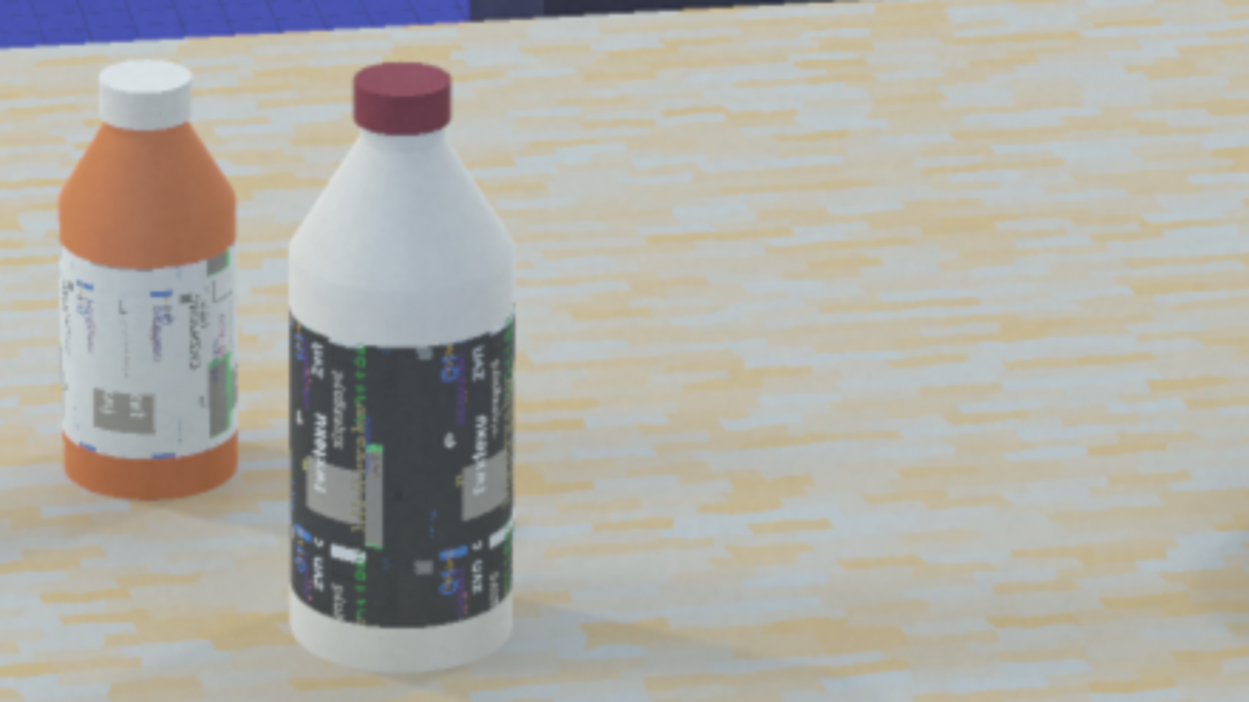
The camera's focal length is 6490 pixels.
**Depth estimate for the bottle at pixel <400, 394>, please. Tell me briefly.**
Depth: 1.97 m.

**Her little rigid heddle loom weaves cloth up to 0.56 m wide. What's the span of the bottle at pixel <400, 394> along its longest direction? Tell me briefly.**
0.19 m or so.

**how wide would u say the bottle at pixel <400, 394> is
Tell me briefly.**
About 0.07 m across.

